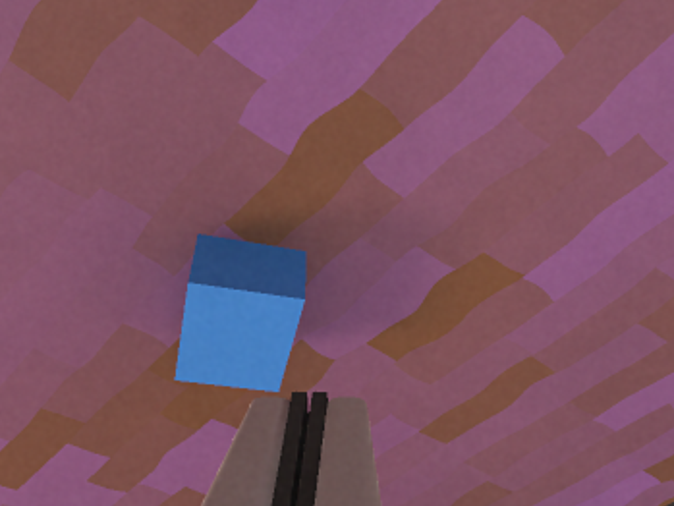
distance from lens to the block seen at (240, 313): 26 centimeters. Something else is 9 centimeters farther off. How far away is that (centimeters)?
35
